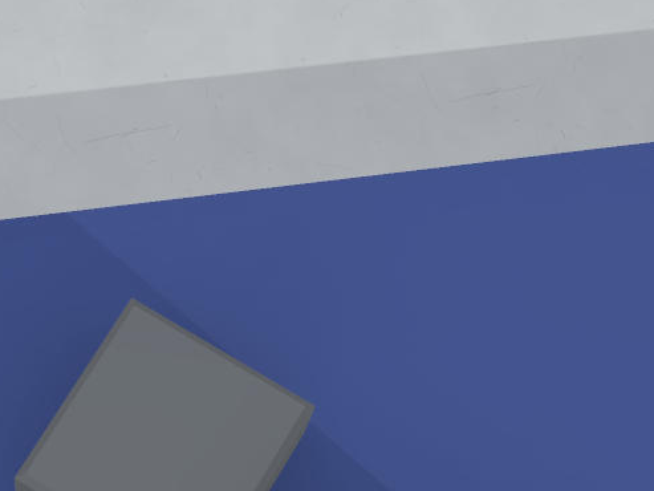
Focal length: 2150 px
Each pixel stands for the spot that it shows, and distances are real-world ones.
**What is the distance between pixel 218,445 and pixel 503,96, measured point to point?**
Approximately 1.759m

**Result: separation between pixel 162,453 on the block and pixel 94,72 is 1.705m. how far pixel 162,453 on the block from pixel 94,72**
1.705m

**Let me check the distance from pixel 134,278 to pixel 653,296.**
Approximately 0.088m

